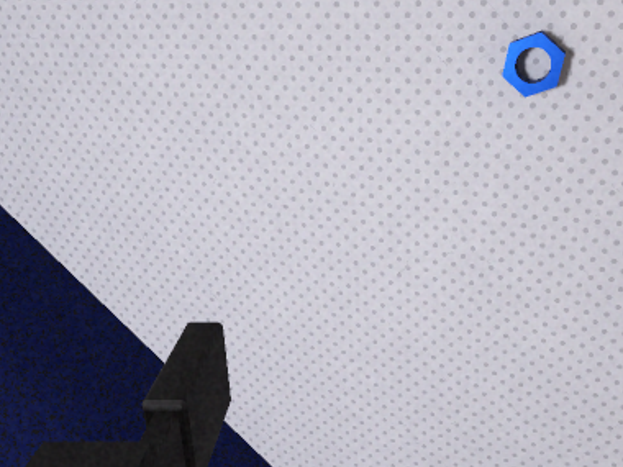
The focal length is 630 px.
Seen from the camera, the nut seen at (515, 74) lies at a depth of 0.363 m.
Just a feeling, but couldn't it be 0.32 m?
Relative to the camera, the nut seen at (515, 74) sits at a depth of 0.363 m.
